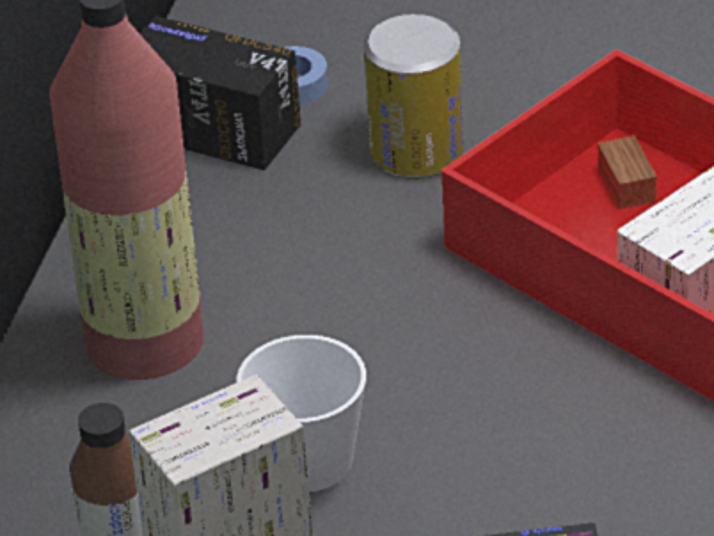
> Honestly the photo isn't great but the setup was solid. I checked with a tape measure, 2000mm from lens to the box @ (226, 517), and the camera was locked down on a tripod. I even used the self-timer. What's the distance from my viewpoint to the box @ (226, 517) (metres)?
Depth: 2 m.
